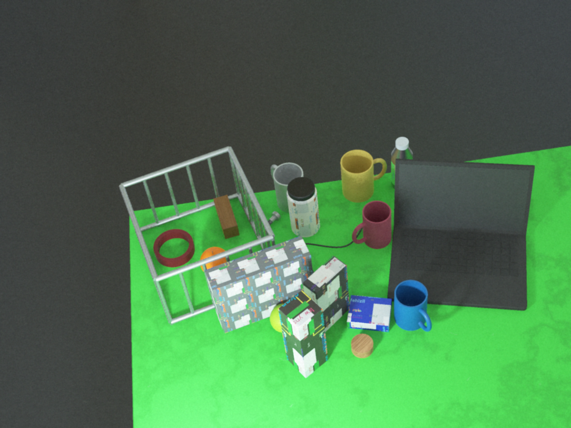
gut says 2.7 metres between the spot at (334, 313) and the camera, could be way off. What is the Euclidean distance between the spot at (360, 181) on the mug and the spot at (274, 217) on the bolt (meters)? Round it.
About 0.2 metres.
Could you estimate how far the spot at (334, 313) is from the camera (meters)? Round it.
About 2 metres.
